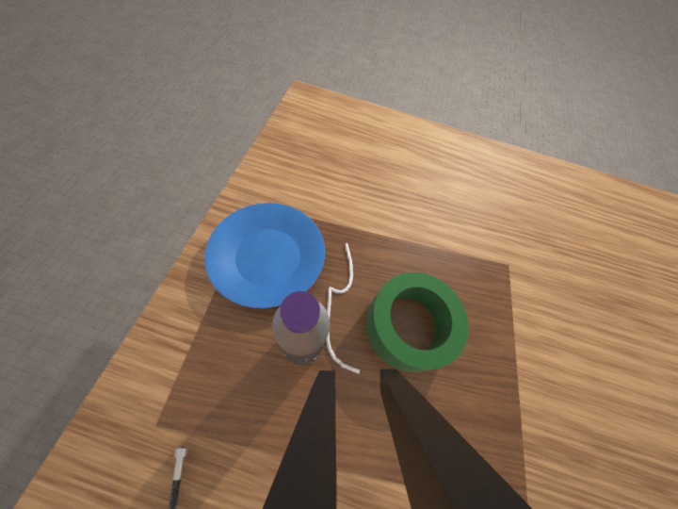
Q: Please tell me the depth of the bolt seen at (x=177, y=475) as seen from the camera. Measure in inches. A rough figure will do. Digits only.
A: 11
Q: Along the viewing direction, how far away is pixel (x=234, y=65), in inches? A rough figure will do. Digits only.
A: 62
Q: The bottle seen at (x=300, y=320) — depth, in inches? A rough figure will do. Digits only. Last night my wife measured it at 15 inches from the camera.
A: 15
